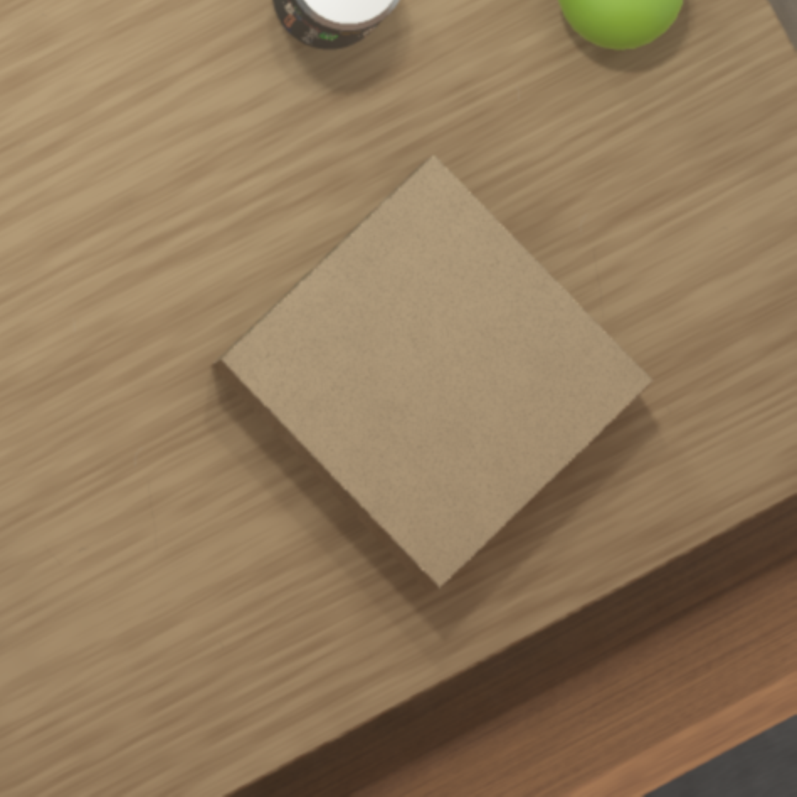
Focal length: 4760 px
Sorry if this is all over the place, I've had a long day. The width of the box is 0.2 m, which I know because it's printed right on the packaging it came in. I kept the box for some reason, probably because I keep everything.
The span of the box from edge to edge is 0.2 m.
